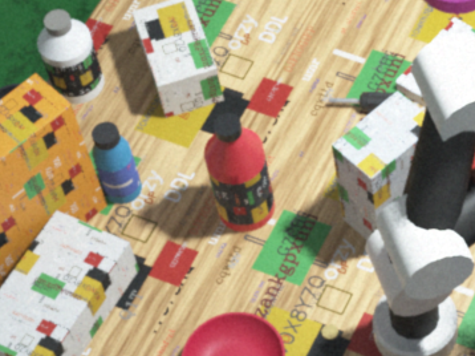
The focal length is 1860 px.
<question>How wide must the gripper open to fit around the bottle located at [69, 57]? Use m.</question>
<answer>0.06</answer>
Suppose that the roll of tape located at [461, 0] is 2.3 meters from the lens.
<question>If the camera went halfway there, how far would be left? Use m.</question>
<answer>1.15</answer>
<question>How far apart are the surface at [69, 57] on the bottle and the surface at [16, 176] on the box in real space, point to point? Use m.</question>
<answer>0.22</answer>
